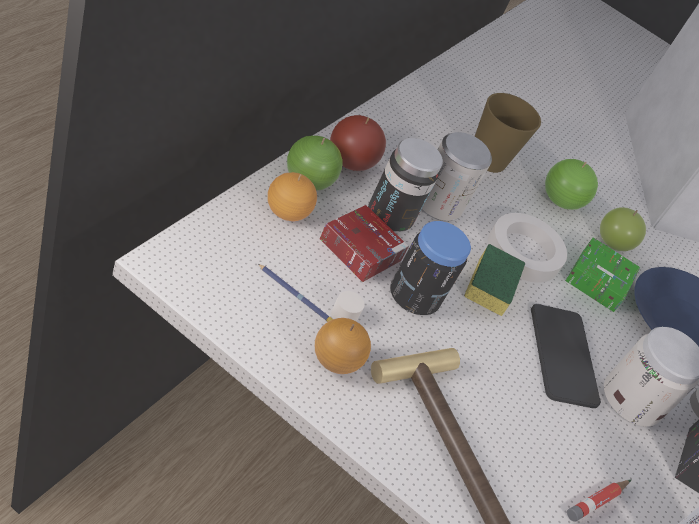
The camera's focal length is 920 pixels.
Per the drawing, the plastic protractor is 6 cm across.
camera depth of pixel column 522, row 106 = 142 cm
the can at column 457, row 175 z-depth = 125 cm
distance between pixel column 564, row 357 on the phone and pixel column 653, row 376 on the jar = 13 cm
